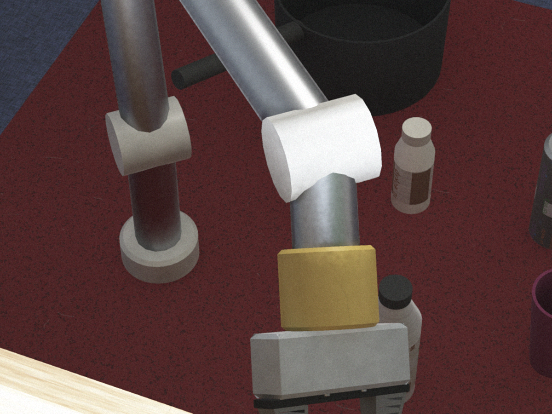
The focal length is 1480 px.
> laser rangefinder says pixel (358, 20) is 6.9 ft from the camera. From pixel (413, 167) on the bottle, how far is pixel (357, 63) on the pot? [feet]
Straight line: 0.6 ft.
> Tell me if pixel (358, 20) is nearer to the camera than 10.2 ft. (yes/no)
Yes.
